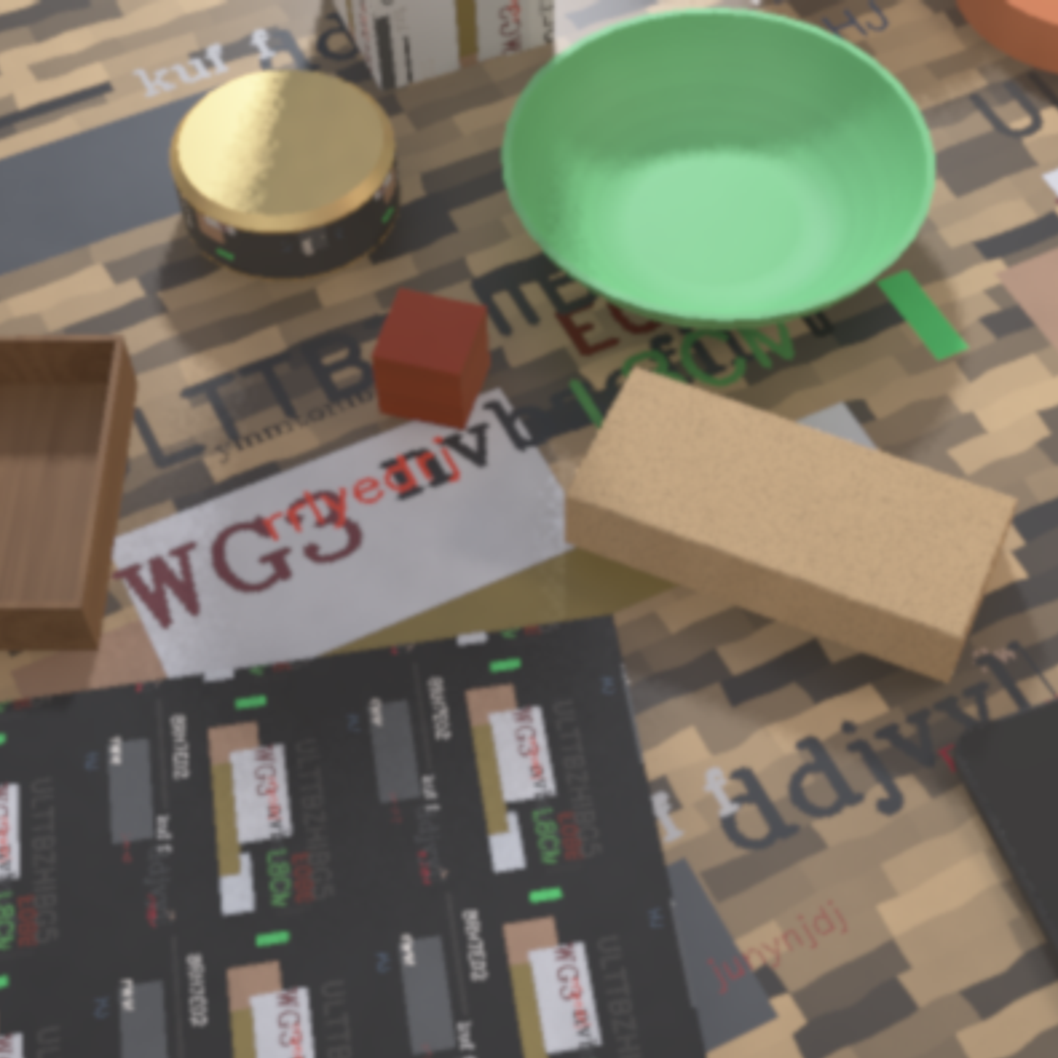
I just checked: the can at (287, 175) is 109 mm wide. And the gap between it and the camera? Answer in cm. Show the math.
Real size ~ 10.9 cm (from the question)
Edges: (178, 193), (395, 157)
Apparent size = sqrt((395 - 178)**2 + (193 - 157)**2) = 220 px
Focal length ~ 1920 px
Depth = focal length * real size / apparent size = 1920 * 10.9 / 220 = 95.1 cm
